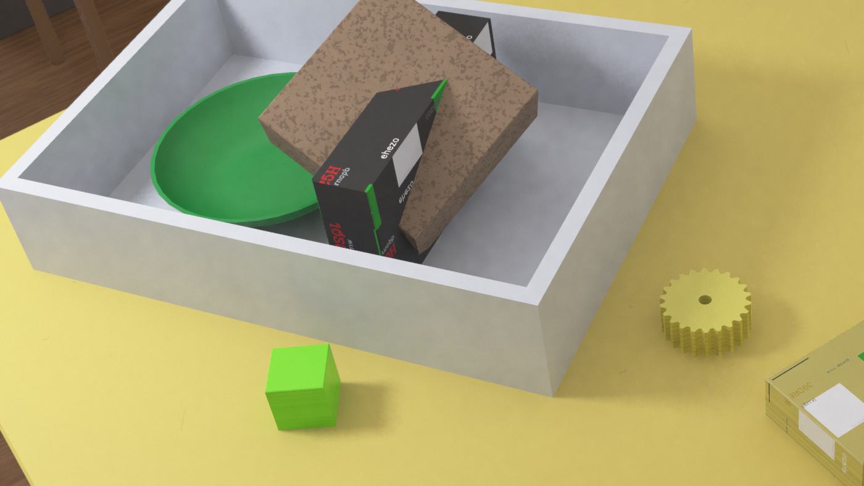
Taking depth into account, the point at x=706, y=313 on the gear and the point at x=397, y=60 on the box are 24.6 centimetres apart.
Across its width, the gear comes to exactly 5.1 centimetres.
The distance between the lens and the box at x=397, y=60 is 91.8 centimetres.
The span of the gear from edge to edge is 5.1 centimetres.
